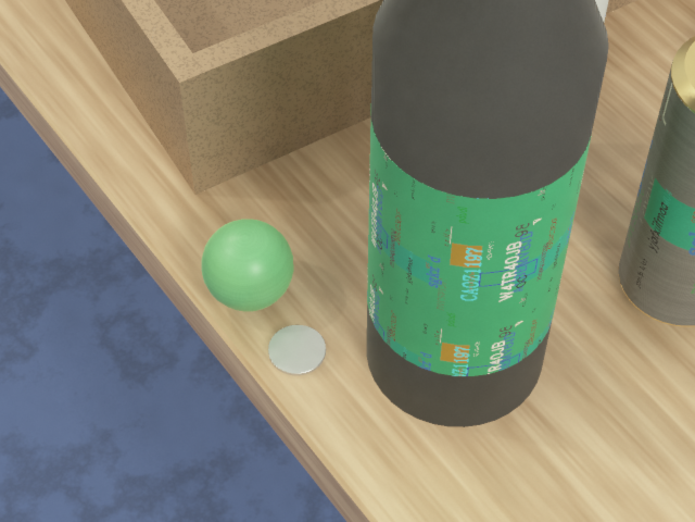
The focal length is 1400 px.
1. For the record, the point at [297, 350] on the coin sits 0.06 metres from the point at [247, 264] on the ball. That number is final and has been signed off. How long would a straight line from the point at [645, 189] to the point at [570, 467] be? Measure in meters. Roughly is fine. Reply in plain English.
Going straight from the point at [645, 189] to the point at [570, 467] covers 0.16 metres.
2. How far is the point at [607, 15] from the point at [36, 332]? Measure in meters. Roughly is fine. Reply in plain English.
The direct distance between the point at [607, 15] and the point at [36, 332] works out to 1.35 metres.
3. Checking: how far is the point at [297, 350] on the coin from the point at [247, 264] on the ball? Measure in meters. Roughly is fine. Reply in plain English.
The point at [297, 350] on the coin and the point at [247, 264] on the ball are 0.06 metres apart.
